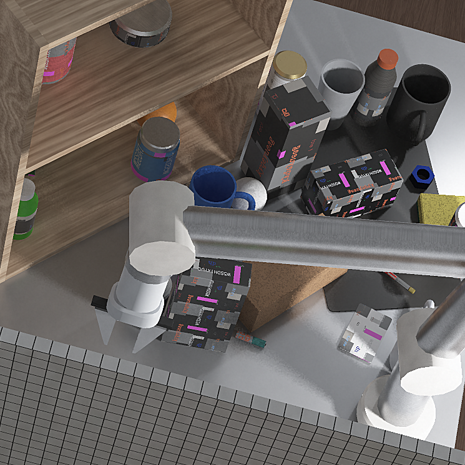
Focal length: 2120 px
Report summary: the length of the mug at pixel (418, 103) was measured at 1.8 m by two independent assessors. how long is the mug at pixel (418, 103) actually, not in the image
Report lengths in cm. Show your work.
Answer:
1.8 m can't be right, so I'll go by the picture.
Distance: about 328.7 cm
Edge pixels: (401, 139), (434, 67)
Apparent size = sqrt((434 - 401)^2 + (139 - 67)^2) = 79 px
Physical size = distance * apparent size / focal length = 328.7 * 79 / 2120 = 12.2 cm
